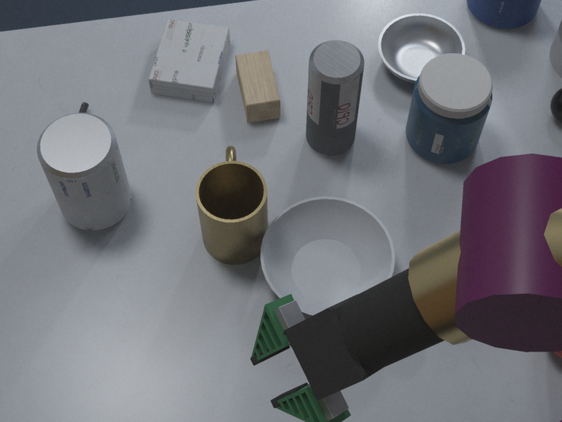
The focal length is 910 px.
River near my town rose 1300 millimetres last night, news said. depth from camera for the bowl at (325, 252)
909 millimetres.
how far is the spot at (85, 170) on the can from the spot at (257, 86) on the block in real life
232 millimetres.
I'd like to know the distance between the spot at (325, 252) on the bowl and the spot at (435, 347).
143 millimetres.
